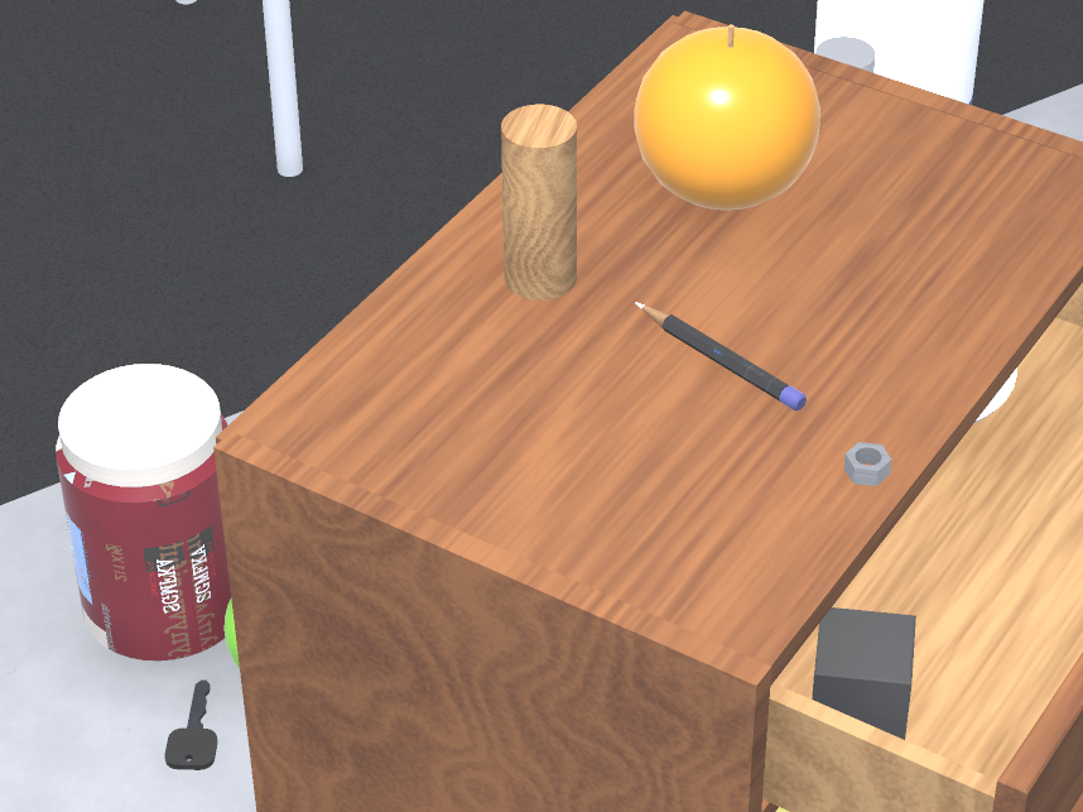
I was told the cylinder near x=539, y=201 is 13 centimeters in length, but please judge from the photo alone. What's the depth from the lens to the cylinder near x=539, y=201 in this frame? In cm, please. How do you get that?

Actual size ~ 8.6 cm
Opposite edges: (538, 105), (538, 299)
Size in pixels = 299 - 105 = 194 px
Focal length ~ 2700 px
Depth = focal length * actual size / size in pixels = 2700 * 8.6 / 194 = 119.7 cm
